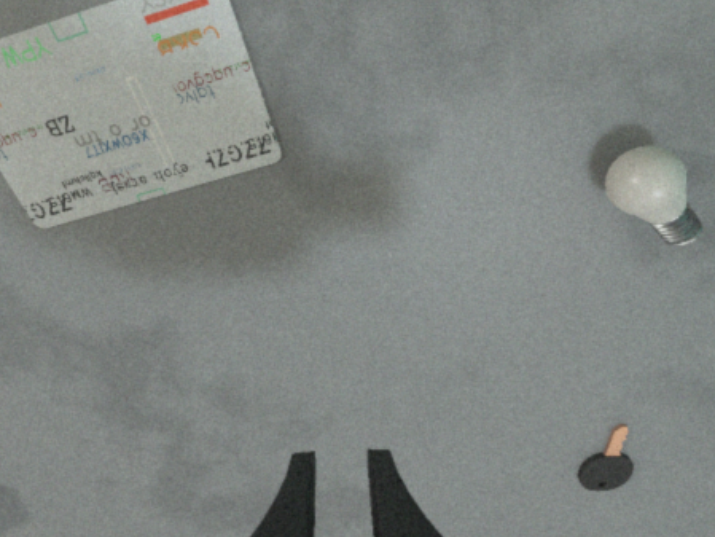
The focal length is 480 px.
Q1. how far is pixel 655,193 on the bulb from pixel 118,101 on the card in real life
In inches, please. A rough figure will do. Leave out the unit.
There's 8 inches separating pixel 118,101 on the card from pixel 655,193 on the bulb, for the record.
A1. 8

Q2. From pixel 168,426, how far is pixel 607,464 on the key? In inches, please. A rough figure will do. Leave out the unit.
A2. 10

